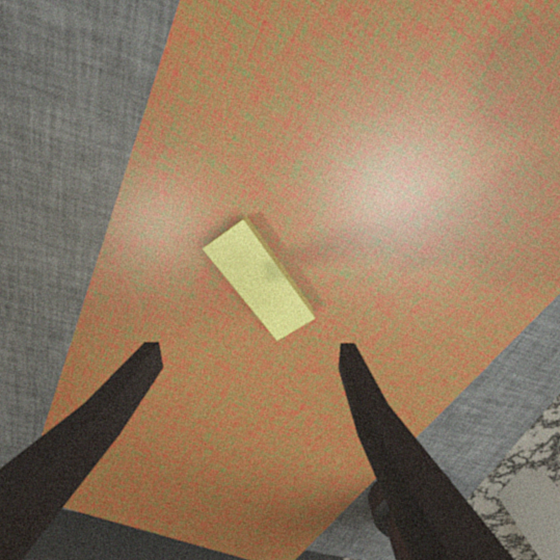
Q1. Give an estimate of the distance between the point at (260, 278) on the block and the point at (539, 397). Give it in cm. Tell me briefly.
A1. My estimate is 27 cm.

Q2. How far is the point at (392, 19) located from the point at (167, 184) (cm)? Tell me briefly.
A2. It's about 16 cm.

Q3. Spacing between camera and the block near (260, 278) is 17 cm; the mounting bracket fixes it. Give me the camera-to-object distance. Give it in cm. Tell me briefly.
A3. According to the information above, 17 cm.

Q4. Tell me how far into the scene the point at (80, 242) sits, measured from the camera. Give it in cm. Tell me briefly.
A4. The depth is 18 cm.

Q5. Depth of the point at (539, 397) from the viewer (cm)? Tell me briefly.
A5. Depth: 23 cm.

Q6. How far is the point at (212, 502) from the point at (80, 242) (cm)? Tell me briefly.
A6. 28 cm

